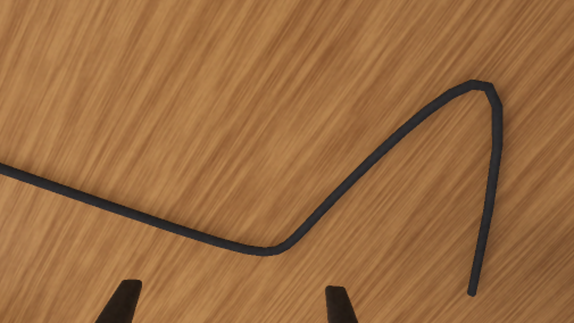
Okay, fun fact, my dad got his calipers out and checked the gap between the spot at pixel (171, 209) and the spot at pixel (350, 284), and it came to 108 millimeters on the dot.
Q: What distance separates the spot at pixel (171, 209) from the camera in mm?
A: 264 millimeters
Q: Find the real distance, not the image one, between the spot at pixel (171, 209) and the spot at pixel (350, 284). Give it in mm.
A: 108 millimeters
